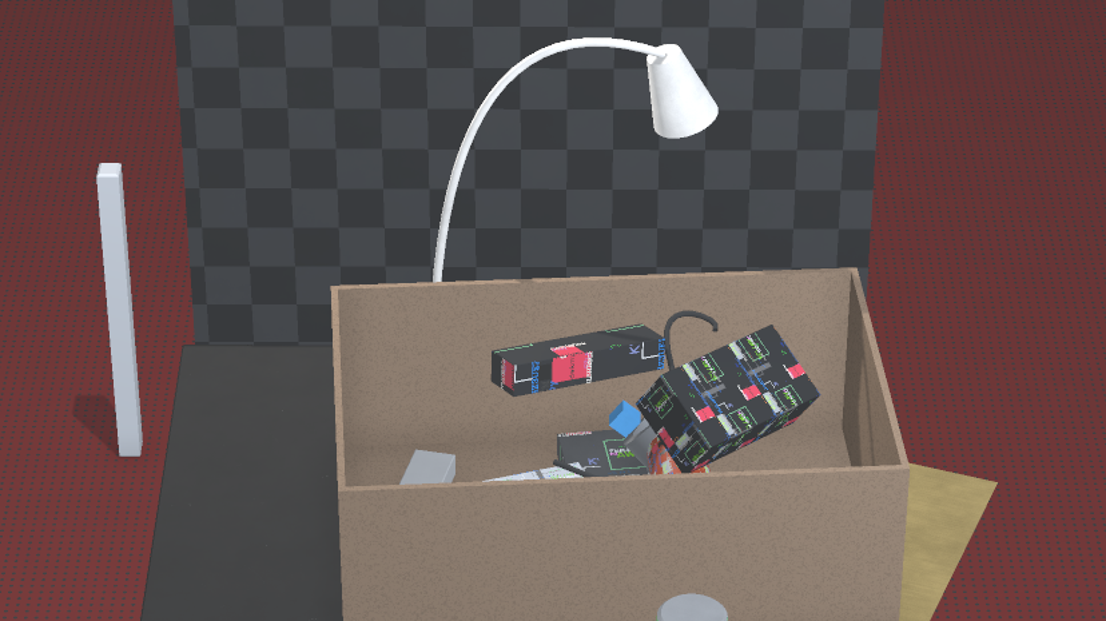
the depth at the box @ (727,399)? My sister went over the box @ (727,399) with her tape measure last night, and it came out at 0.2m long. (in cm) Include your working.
Physical span = 20.0 cm (given)
Endpoints: (654, 433), (799, 364)
Span in pixels = √((799 − 654)² + (433 − 364)²) = 161 px
Focal length ≈ 3570 px
Distance = focal length × physical span ÷ span in pixels = 3570 × 20.0 ÷ 161 = 443.5 cm
